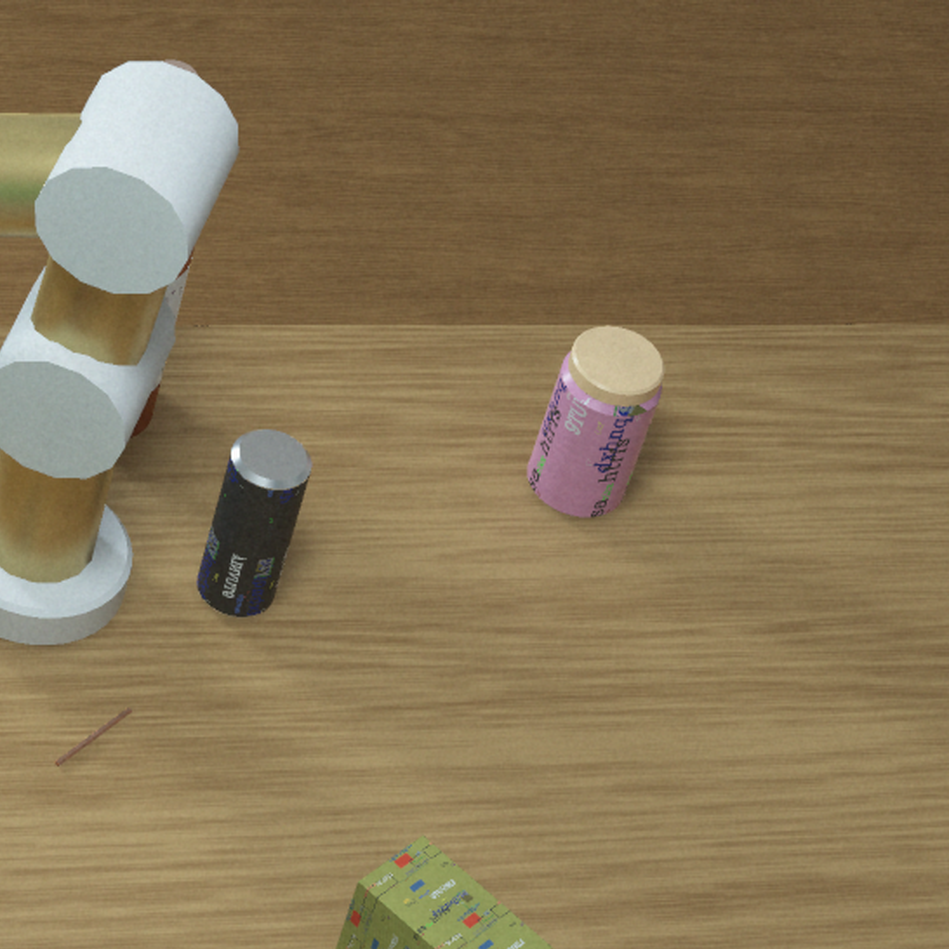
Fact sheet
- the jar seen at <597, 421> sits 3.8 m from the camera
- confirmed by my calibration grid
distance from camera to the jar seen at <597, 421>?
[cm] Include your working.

Distance ≈ 380.0 cm (as stated)
Answer: 380.0 cm
